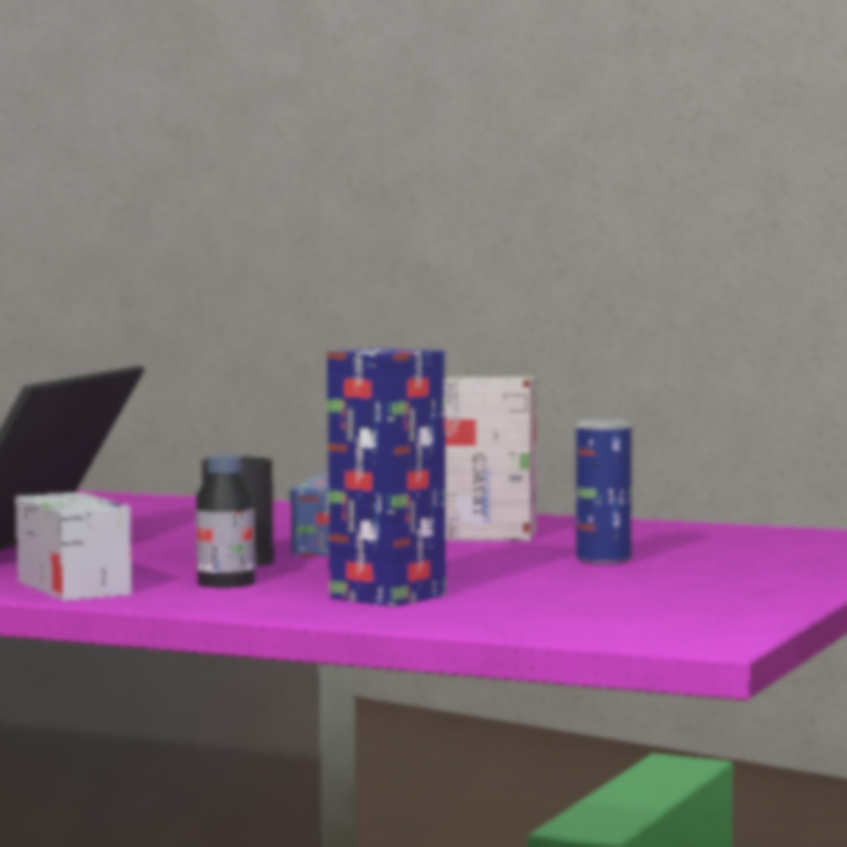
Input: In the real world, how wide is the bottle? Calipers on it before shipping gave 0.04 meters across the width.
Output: 0.04 meters.
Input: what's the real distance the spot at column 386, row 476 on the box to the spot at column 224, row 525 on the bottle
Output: 0.15 meters.
